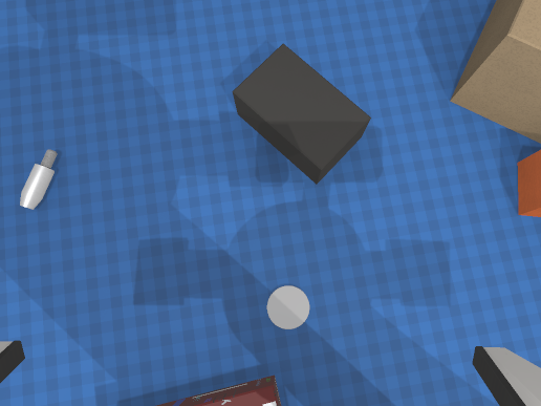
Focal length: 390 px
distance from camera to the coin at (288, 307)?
21.4 cm

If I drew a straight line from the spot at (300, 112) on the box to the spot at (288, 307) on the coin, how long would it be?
10.8 cm

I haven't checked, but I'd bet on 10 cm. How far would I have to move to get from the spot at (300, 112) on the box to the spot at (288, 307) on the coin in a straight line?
10.8 cm

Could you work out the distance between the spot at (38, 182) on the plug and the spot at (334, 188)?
17 cm

